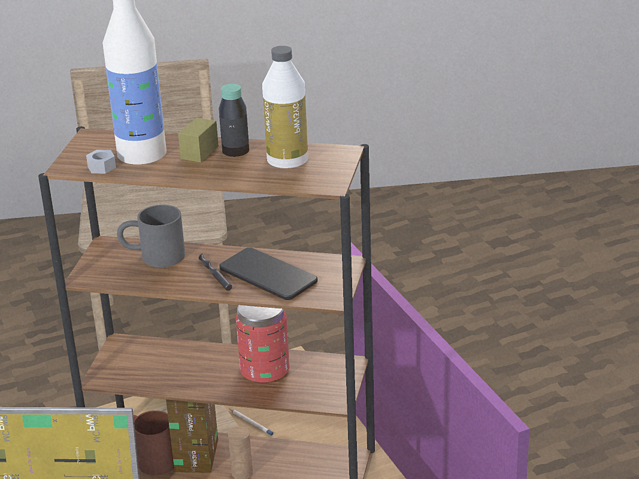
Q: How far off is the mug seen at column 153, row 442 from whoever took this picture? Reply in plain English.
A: The mug seen at column 153, row 442 is at a depth of 7.5 feet.
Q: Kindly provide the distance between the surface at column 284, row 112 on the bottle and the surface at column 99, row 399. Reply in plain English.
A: A straight line from the surface at column 284, row 112 on the bottle to the surface at column 99, row 399 would be 7.5 feet long.
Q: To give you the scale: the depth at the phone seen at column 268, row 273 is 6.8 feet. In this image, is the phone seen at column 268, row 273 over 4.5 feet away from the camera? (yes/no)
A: Yes
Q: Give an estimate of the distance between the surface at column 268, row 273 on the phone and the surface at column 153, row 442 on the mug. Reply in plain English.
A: Straight-line distance, the surface at column 268, row 273 on the phone to the surface at column 153, row 442 on the mug: 1.3 feet.
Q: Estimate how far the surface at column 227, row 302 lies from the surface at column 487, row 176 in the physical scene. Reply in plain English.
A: Measured in 3D, the distance from the surface at column 487, row 176 to the surface at column 227, row 302 is 10.3 feet.
